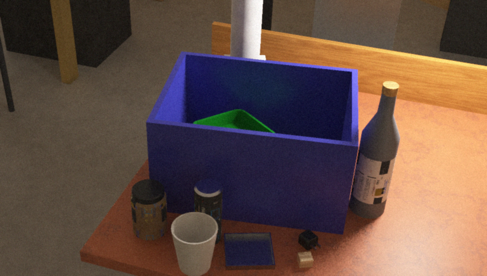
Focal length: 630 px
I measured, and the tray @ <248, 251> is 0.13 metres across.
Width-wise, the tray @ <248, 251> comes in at 0.13 metres.
